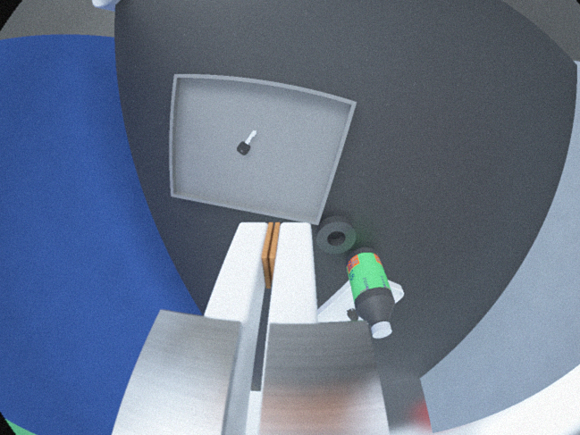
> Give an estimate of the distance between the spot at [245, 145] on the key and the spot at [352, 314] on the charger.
44.2 centimetres
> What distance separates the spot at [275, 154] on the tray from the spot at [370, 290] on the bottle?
25.2 centimetres
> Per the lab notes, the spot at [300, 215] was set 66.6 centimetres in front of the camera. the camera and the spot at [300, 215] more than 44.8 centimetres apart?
yes
